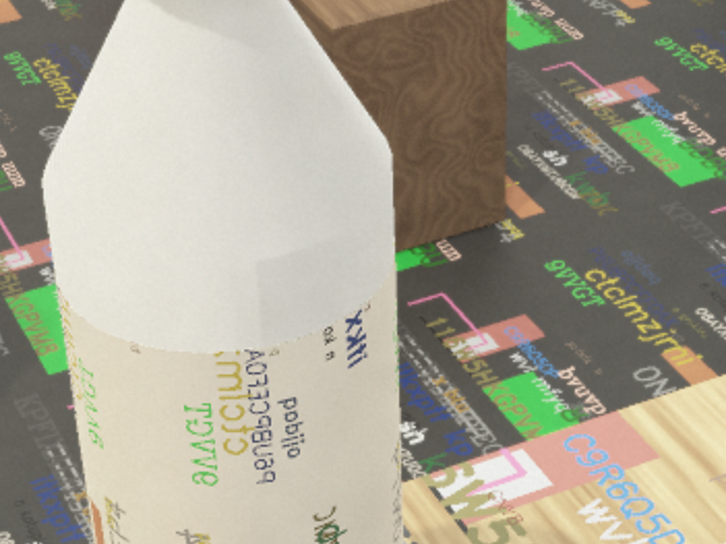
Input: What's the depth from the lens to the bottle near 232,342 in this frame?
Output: 36.9 cm
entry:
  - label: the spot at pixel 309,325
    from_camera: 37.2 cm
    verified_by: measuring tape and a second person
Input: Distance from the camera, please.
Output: 37.2 cm
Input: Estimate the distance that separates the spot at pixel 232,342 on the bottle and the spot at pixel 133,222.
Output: 2.9 cm
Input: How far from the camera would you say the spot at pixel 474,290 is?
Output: 169.3 cm
